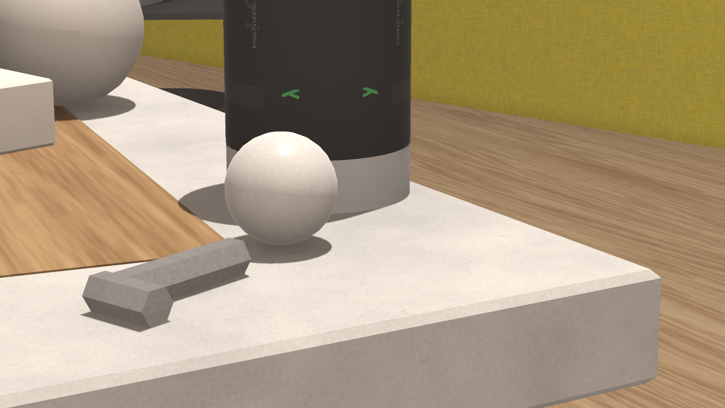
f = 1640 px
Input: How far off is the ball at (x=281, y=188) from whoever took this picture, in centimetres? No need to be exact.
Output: ~40 cm
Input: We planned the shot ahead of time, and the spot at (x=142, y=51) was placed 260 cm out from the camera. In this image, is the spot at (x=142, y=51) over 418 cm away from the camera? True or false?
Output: false
